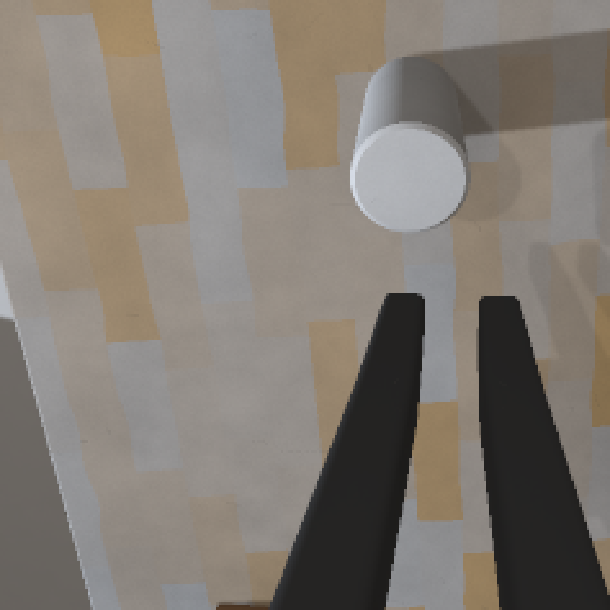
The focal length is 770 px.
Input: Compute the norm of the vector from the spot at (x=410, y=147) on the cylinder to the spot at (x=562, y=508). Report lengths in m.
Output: Around 0.117 m, point to point.
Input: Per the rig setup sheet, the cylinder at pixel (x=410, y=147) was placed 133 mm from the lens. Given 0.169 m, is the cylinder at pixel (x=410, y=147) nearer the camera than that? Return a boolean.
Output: True
